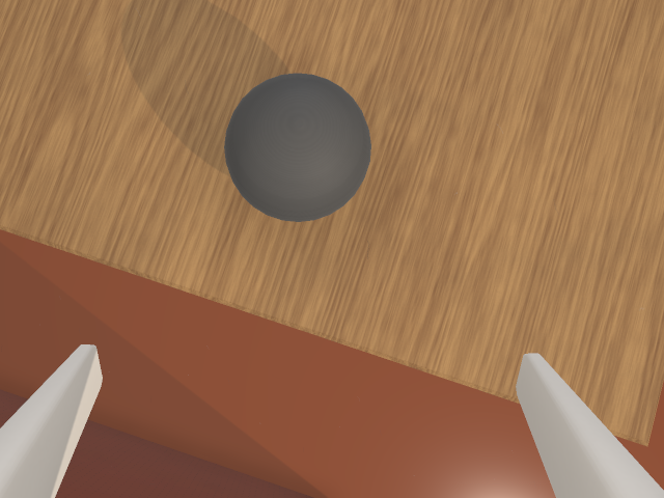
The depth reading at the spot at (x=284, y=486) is 1015 millimetres.
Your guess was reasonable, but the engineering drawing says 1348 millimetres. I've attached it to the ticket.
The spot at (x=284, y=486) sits 1348 millimetres from the camera.
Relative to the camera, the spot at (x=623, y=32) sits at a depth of 390 millimetres.
